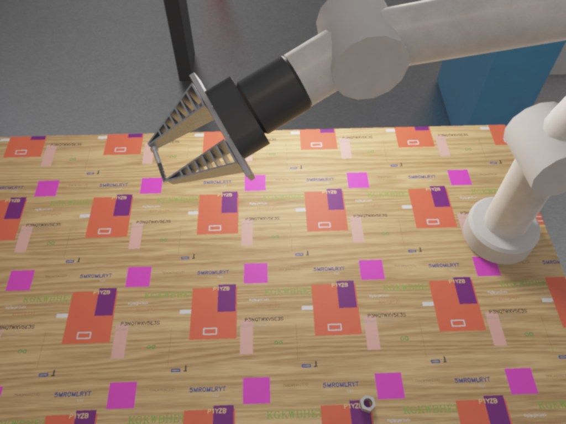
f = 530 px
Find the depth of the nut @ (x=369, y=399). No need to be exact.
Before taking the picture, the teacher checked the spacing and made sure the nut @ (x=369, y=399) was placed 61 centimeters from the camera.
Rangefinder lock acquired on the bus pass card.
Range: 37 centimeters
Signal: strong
According to the information above, 61 centimeters.
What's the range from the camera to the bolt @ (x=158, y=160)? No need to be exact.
The camera is 52 centimeters from the bolt @ (x=158, y=160).
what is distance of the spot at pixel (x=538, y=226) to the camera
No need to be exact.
72 centimeters from the camera.
